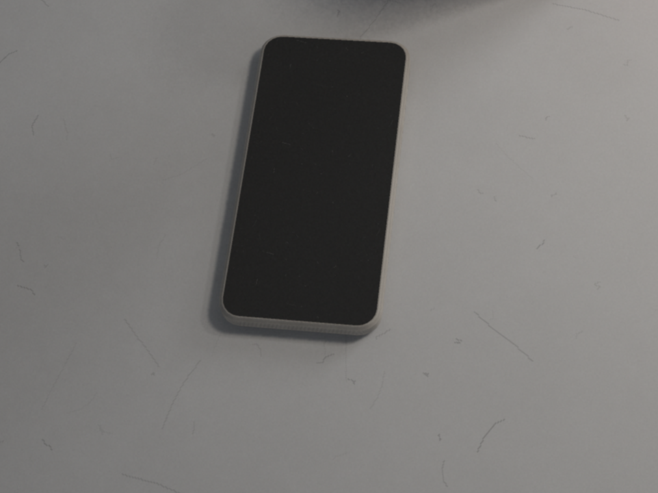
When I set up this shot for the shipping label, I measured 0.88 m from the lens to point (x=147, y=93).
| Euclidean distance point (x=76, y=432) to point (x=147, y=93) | 0.229 m. |
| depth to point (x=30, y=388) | 0.8 m. |
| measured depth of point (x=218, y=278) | 0.819 m. |
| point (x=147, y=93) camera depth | 0.88 m. |
